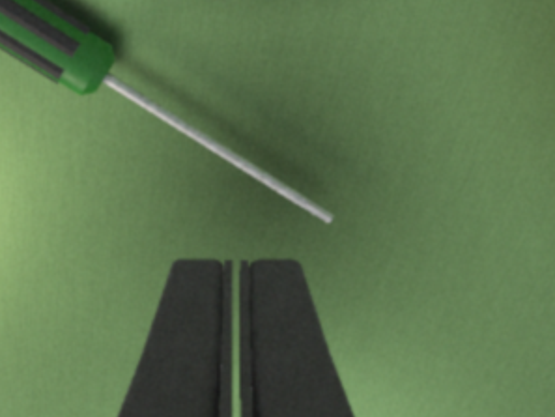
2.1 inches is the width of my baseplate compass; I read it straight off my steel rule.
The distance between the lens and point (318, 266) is 8.7 inches.
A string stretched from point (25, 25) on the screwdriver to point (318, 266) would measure 4.8 inches.
